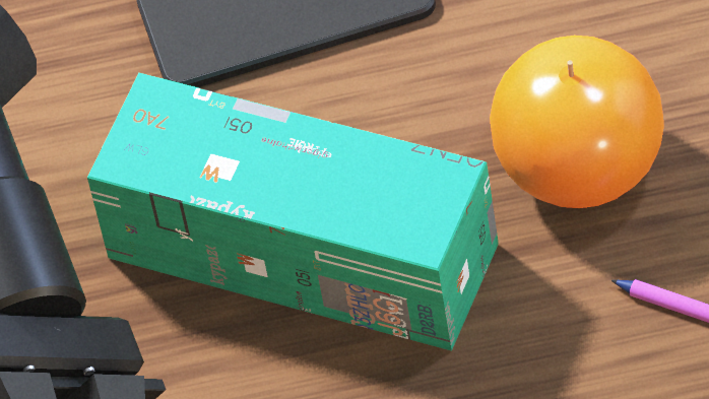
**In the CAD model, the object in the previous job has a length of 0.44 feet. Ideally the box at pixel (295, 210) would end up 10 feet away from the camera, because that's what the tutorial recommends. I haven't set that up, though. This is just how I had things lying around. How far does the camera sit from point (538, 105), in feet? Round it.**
about 8 feet

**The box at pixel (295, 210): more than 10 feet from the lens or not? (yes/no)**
no

